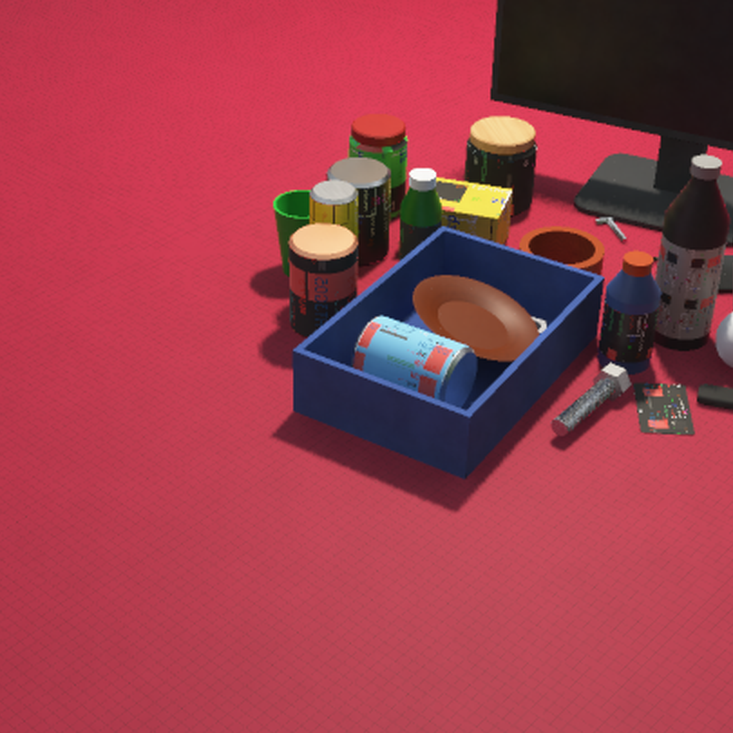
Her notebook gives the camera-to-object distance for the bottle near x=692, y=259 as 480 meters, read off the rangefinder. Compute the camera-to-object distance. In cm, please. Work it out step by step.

480 meters can't be right, so I'll go by the picture.
Actual size ≈ 6.5 cm
Opposite edges: (660, 247), (723, 258)
Size in pixels = √((723 − 660)² + (258 − 247)²) = 64 px
Focal length ≈ 1460 px
Depth = focal length × actual size ÷ size in pixels = 1460 × 6.5 ÷ 64 = 148.3 cm
